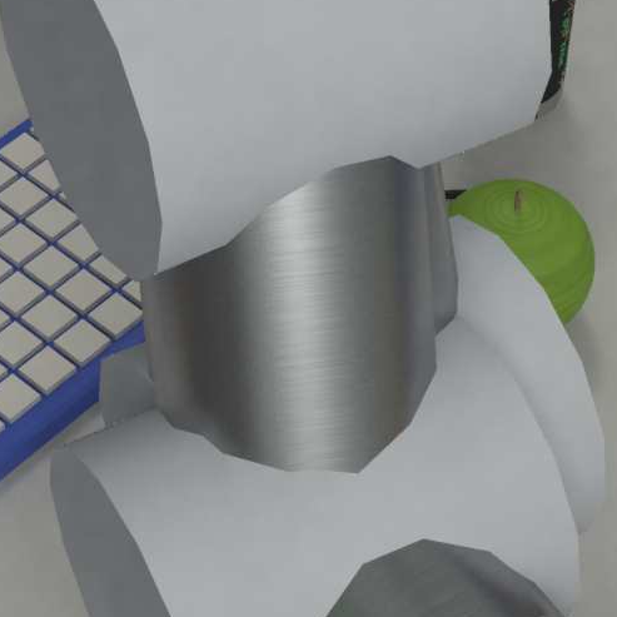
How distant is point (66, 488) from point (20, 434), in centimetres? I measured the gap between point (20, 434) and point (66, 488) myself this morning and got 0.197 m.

19.7 cm

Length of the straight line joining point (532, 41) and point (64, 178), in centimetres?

14.1 cm

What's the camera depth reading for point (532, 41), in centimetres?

55.8 cm

